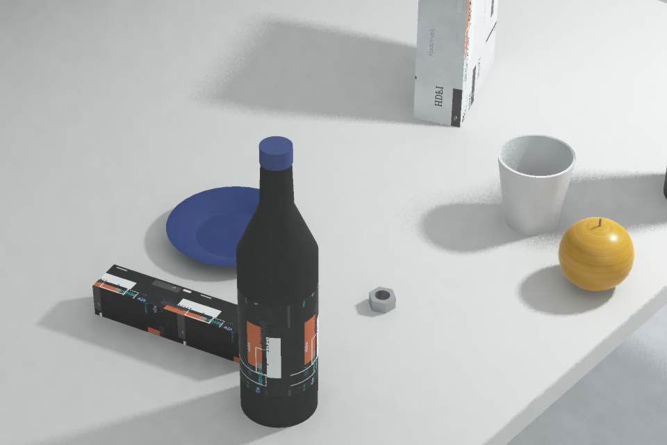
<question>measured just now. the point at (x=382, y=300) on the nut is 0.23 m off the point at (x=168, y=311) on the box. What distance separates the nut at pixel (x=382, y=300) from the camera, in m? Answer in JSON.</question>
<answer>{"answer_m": 1.84}</answer>
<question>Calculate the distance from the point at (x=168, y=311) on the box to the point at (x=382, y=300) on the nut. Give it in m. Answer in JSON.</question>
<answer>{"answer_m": 0.23}</answer>
